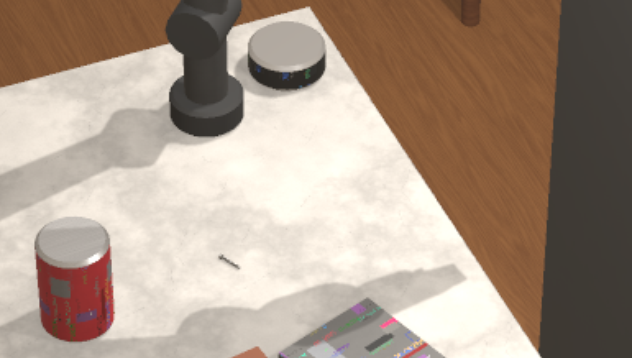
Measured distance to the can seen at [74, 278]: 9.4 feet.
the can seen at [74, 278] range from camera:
9.4 feet
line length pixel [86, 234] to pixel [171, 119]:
1 foot
